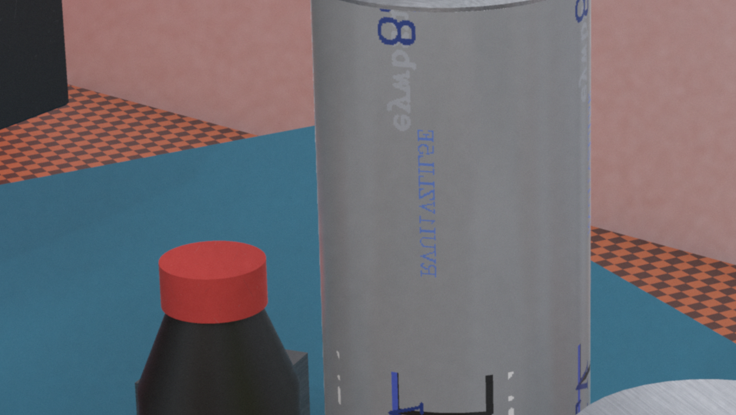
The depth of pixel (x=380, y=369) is 63.9 cm.
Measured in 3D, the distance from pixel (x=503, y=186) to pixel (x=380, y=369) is 5.5 cm.
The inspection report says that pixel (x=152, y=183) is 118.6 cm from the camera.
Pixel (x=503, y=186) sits 61.9 cm from the camera.
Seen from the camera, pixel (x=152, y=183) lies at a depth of 118.6 cm.
